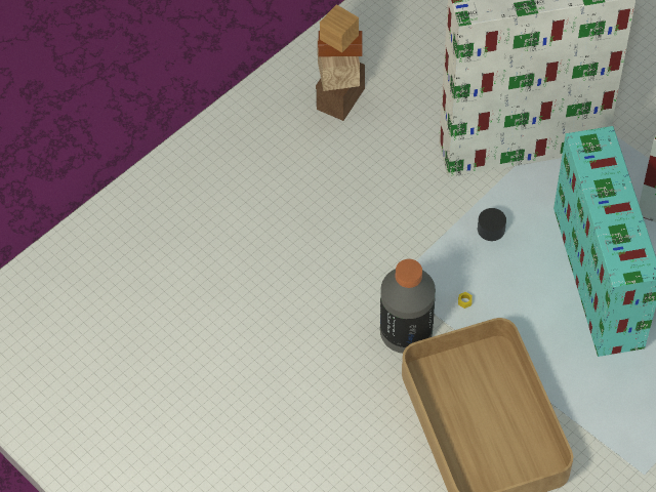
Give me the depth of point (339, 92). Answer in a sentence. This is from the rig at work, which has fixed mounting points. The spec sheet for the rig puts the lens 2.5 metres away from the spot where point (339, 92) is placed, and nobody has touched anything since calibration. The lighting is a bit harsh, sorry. Seen from the camera, point (339, 92) lies at a depth of 2.5 metres.
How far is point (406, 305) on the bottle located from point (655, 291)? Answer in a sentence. The distance from point (406, 305) on the bottle to point (655, 291) is 0.29 metres.
